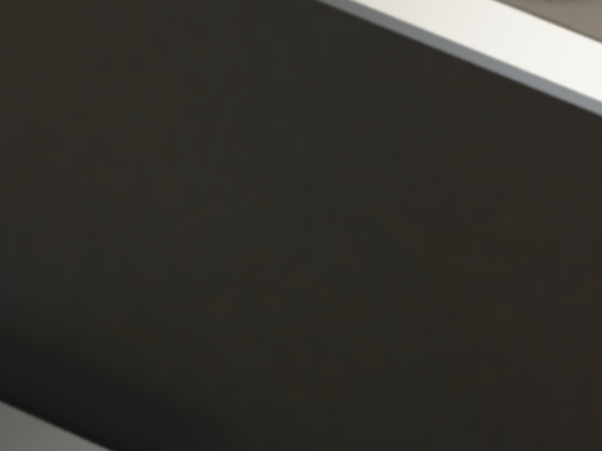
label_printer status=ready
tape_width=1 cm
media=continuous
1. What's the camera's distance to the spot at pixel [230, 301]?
about 36 cm
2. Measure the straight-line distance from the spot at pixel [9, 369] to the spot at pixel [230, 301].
about 8 cm
